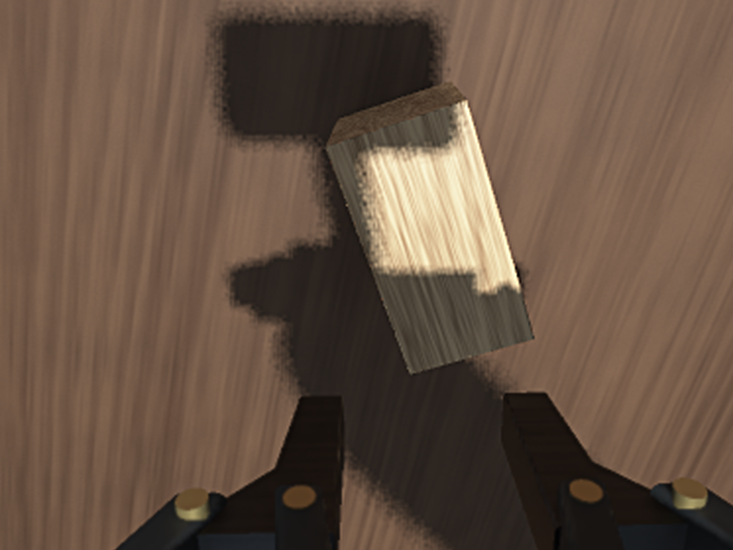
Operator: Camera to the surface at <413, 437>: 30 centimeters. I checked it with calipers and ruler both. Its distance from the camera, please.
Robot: 30 centimeters
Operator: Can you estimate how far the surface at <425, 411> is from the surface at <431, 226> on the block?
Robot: about 12.2 centimeters
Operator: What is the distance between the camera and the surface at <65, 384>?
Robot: about 29.4 centimeters
